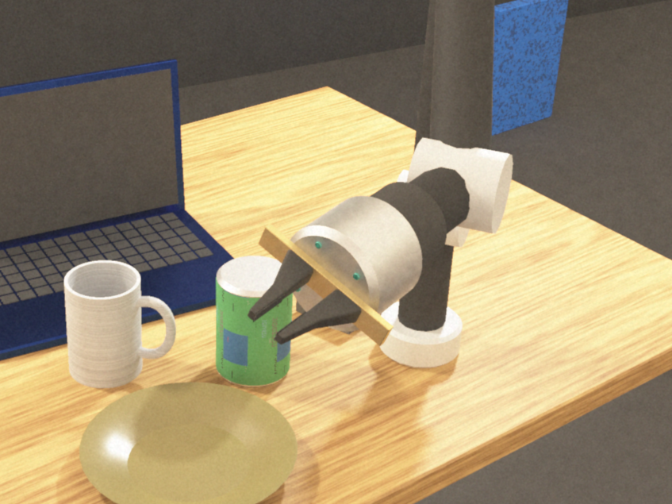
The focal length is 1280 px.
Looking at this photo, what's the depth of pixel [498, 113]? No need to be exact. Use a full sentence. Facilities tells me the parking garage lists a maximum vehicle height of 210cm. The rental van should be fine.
The distance from the camera to pixel [498, 113] is 380cm.
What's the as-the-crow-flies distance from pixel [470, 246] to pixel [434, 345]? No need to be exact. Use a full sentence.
The segment joining pixel [470, 246] and pixel [434, 345] has a length of 27cm.
